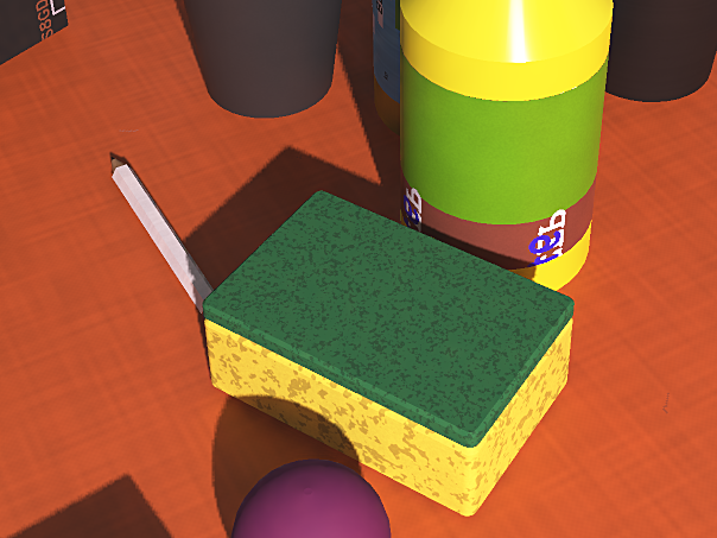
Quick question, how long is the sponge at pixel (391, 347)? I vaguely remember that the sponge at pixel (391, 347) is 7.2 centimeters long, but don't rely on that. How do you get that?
Distance ≈ 41.1 cm
Endpoints: (241, 263), (540, 418)
Size in pixels = √((540 − 241)² + (418 − 263)²) = 337 px
Focal length ≈ 1440 px
True size = distance × size in pixels / focal length = 41.1 × 337 / 1440 = 9.6 cm
